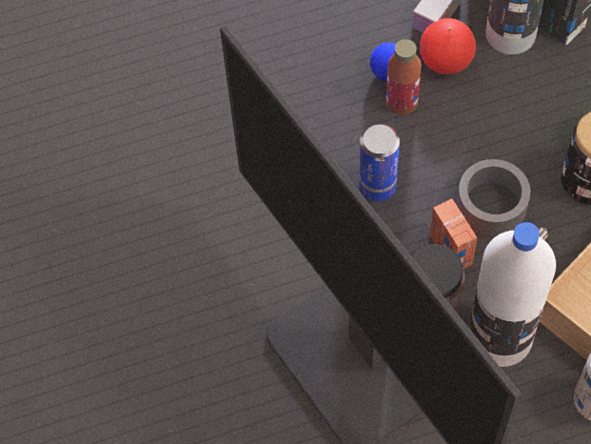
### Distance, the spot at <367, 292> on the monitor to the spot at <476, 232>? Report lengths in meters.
0.38

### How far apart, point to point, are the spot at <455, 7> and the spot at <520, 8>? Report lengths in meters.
0.16

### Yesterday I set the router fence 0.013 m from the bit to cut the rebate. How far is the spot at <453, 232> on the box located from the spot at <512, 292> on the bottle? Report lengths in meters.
0.22

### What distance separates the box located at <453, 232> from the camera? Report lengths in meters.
1.88

